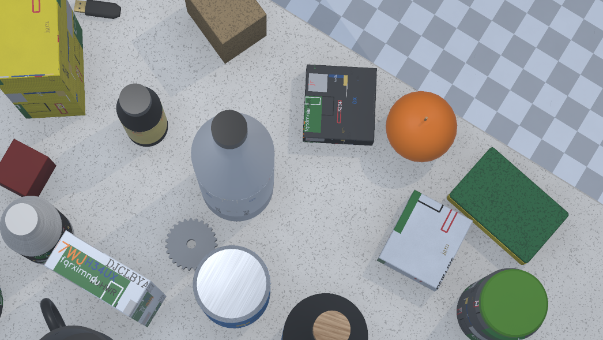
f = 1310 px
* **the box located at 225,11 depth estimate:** 132.1cm
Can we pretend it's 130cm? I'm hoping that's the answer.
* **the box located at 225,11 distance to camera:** 132.1cm
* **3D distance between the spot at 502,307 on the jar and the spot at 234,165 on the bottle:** 28.6cm
